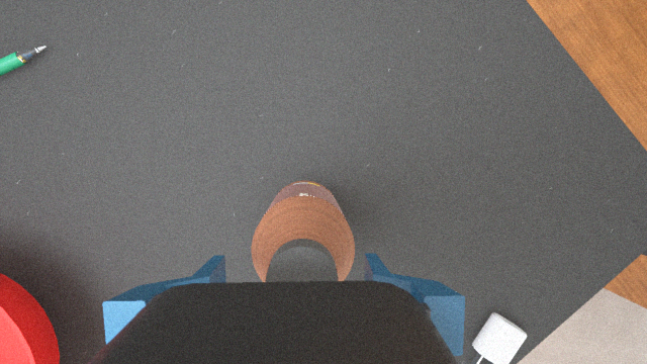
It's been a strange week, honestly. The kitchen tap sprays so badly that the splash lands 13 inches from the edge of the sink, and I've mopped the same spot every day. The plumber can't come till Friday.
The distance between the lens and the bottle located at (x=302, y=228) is 6.8 inches.
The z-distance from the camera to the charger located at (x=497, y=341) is 11.6 inches.
